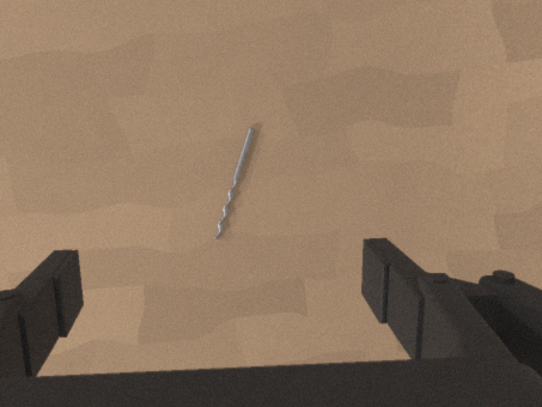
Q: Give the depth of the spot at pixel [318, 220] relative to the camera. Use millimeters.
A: 294 millimetres.
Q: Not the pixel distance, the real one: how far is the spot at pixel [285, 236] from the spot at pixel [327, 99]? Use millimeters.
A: 77 millimetres.
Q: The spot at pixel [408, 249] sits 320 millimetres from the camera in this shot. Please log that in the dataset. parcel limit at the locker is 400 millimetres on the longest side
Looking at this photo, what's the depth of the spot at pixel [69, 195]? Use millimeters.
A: 293 millimetres.
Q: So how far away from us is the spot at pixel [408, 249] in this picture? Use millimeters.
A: 320 millimetres.
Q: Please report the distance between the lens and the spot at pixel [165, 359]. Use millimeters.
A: 322 millimetres.
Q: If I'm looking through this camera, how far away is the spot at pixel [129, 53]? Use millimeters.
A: 278 millimetres.
